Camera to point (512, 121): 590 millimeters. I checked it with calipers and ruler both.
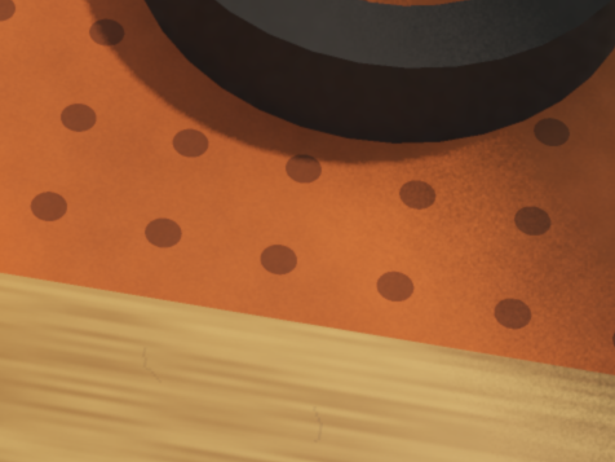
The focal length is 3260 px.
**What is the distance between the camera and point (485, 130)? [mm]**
Approx. 588 millimeters

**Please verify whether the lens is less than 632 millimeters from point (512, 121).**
Yes

